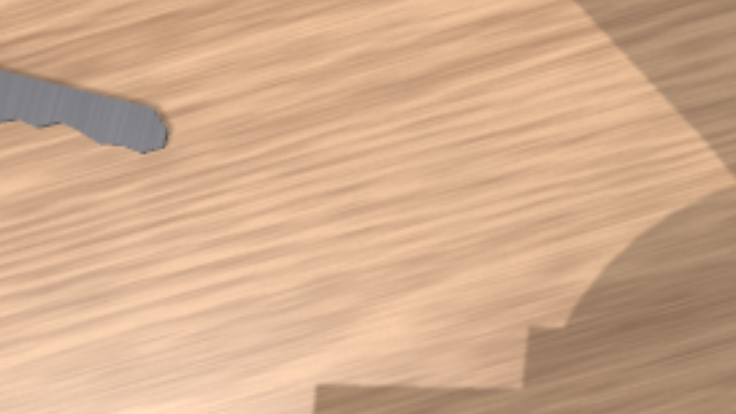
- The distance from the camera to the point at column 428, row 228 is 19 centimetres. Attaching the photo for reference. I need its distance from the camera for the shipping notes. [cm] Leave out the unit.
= 19
